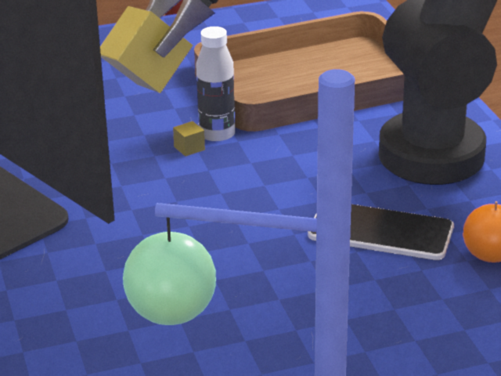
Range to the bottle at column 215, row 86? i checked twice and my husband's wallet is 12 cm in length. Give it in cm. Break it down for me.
Real span ~ 14.1 cm
Endpoints: (213, 26), (216, 140)
Apparent span = sqrt((216 - 213)**2 + (140 - 26)**2) = 114 px
Focal length ~ 1340 px
Distance = focal length * real span / apparent span = 1340 * 14.1 / 114 = 165.7 cm
